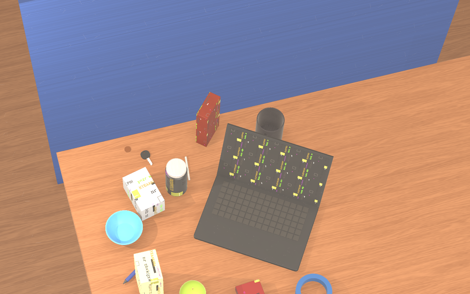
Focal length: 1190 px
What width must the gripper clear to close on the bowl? around 0.11 meters
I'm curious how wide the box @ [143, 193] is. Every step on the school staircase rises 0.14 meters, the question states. around 0.08 meters
